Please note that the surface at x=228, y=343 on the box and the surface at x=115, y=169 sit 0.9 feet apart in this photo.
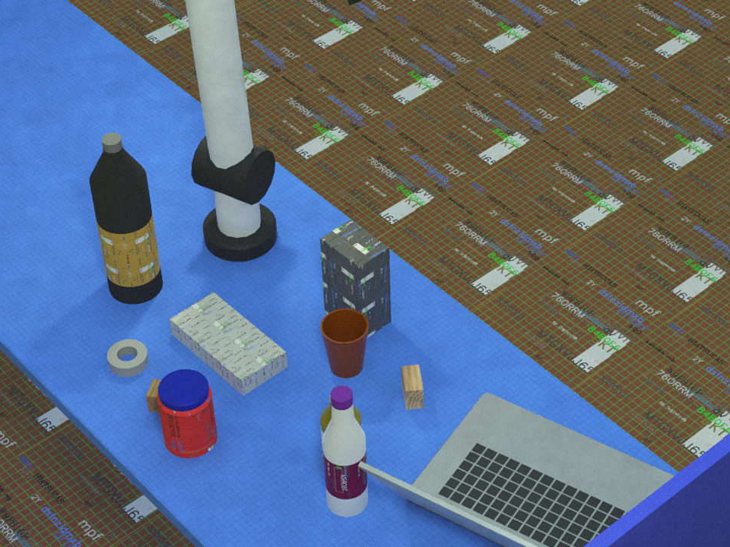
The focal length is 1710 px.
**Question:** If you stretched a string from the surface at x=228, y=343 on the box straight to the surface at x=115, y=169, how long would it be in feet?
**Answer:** Using the given value, 0.9 feet.

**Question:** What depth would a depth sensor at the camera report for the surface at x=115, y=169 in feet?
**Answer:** 7.4 feet from the camera.

